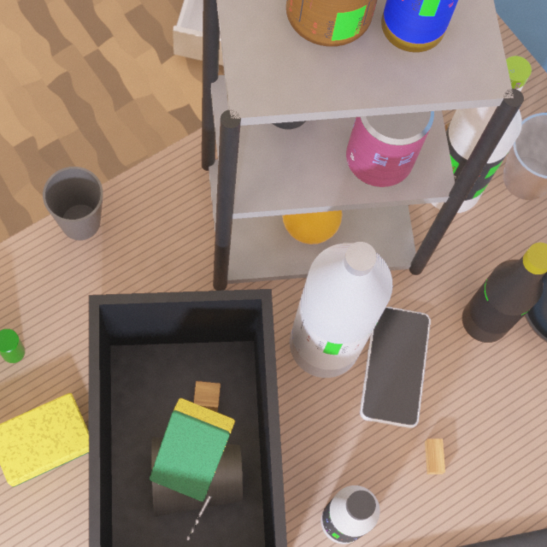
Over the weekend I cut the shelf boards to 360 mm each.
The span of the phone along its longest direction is 144 mm.
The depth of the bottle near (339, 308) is 1085 mm.
